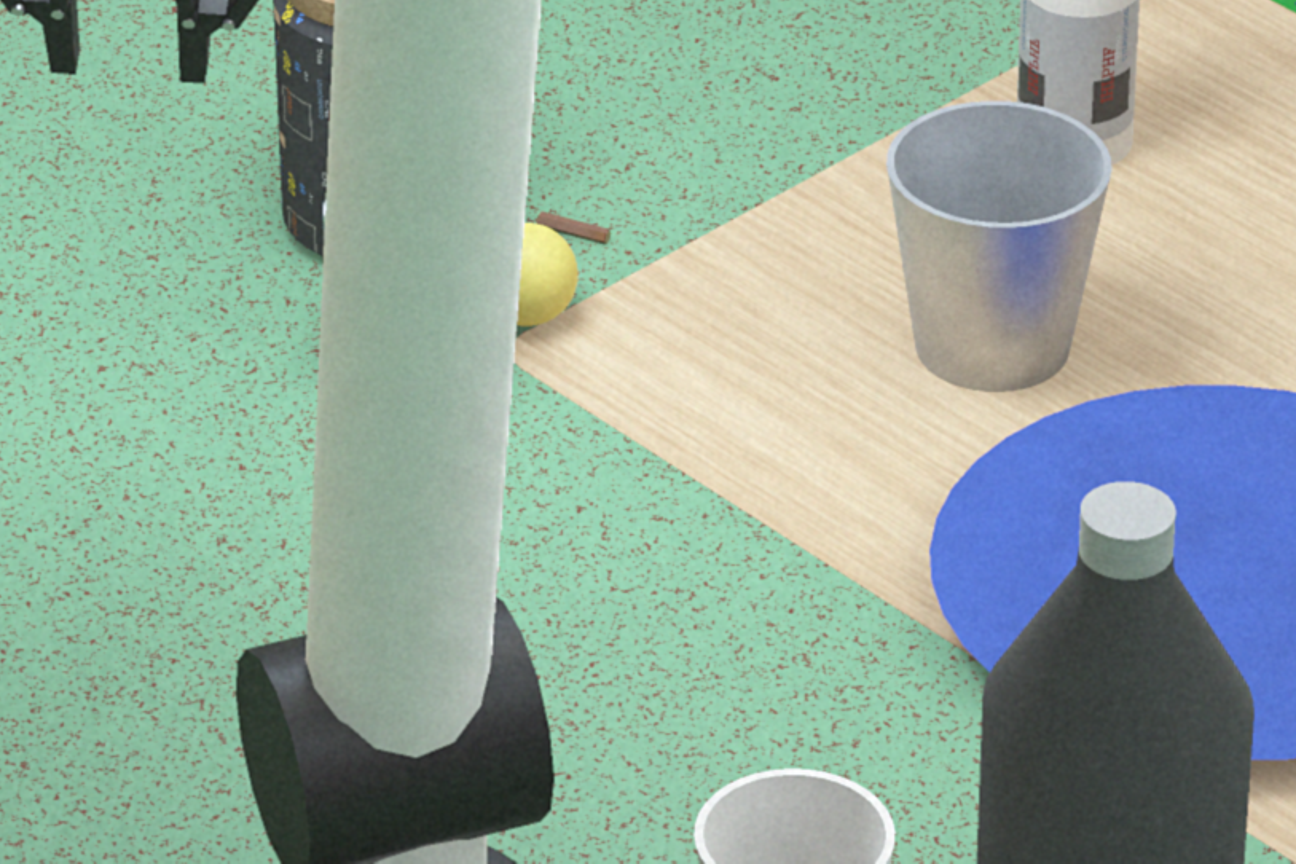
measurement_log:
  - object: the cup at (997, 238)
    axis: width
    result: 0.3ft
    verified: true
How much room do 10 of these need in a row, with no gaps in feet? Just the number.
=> 3
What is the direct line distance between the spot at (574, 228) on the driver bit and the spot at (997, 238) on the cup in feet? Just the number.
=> 0.8
